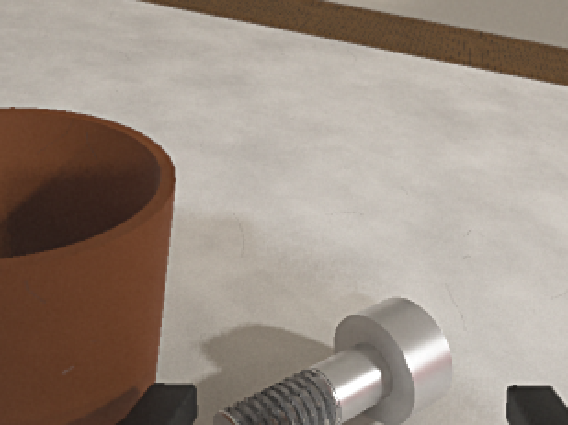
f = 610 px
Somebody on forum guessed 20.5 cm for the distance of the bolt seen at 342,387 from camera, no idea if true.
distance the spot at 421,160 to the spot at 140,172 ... 25.9 cm.
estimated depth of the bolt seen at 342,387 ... 17.3 cm.
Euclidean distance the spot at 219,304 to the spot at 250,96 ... 22.9 cm.
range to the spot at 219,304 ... 24.3 cm.
